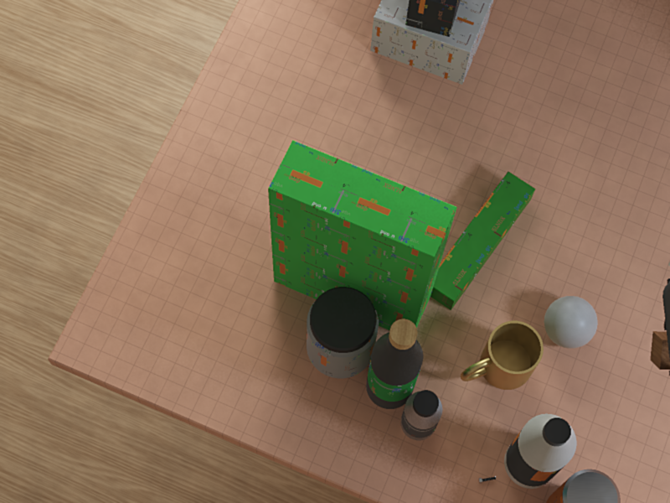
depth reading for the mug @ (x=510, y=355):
1.58 m.
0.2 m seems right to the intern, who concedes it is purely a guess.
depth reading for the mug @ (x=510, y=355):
1.58 m.
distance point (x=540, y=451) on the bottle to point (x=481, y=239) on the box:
0.32 m.
